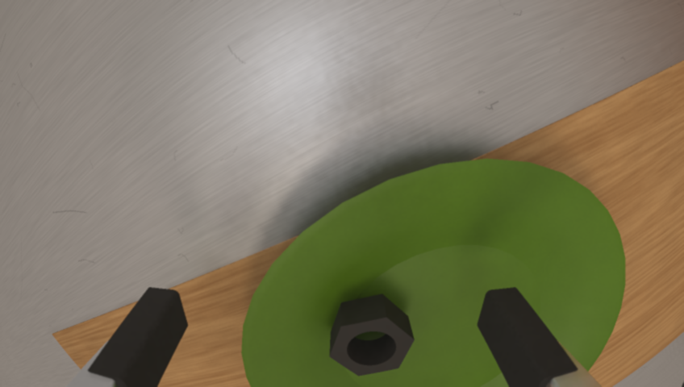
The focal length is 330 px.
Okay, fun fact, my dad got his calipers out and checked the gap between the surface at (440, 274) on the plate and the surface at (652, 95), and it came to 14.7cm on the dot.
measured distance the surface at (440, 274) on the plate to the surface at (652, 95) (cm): 14.7
